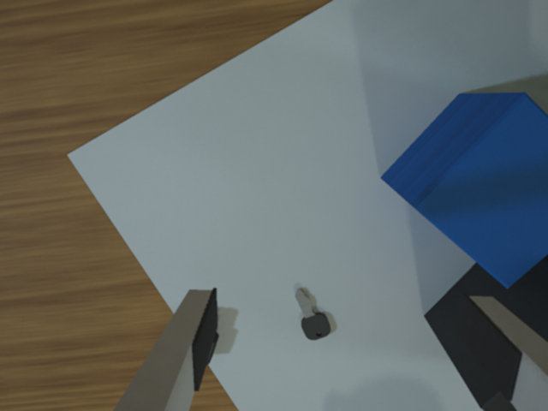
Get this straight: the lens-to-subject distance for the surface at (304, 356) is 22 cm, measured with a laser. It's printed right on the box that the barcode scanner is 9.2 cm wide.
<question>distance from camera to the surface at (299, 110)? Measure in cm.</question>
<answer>About 18 cm</answer>
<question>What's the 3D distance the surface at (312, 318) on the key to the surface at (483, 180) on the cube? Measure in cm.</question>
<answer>About 11.9 cm</answer>
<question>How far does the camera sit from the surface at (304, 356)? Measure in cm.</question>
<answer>22 cm</answer>
